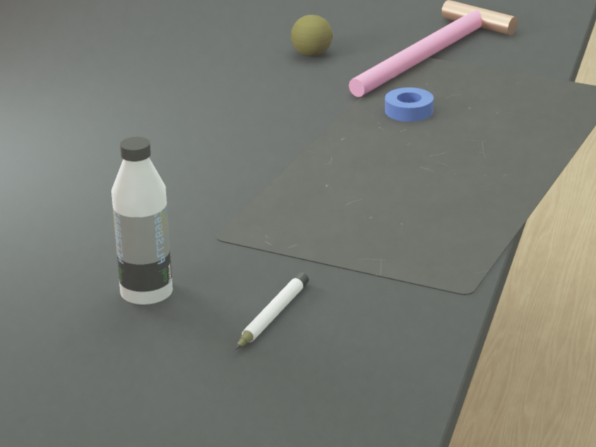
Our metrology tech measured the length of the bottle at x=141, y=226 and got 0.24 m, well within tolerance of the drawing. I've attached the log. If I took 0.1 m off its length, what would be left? That comes to 0.14 m.
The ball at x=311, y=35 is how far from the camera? Depth: 3.05 m.
